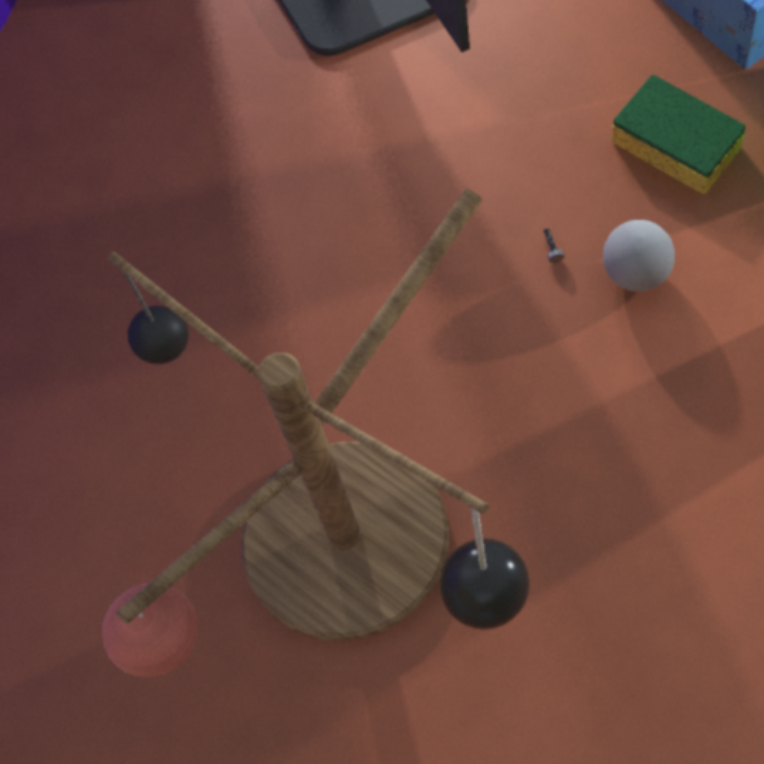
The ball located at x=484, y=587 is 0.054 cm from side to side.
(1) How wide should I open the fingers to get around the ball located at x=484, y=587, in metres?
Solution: It looks closer to 0.054 m, so I'd double-check that 0.054 cm.
